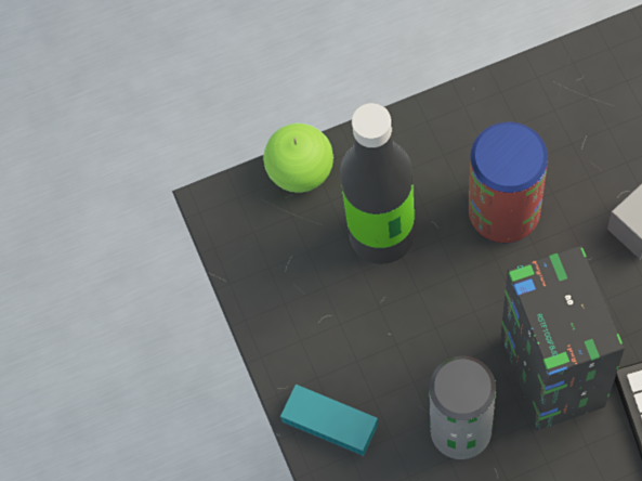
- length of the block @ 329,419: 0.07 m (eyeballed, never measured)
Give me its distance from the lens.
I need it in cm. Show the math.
True size: about 7.9 cm
Opposite edges: (287, 402), (371, 437)
Size in the image = sqrt((371 - 287)^2 + (437 - 402)^2) = 91 px
Focal length: about 1610 px
Depth = focal length * true size / size in the image = 1610 * 7.9 / 91 = 139.8 cm
